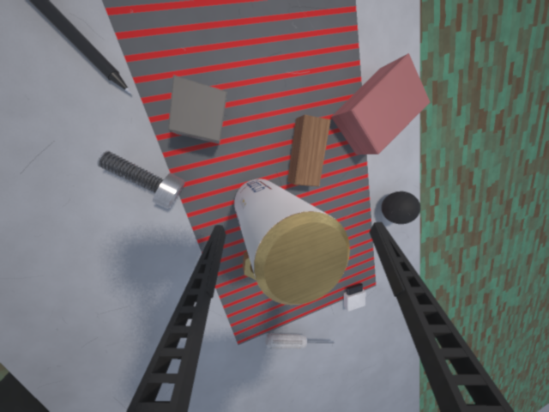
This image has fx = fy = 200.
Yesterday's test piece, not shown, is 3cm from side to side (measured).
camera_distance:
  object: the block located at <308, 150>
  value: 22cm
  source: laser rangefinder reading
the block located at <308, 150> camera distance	22cm.
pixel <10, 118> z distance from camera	17cm.
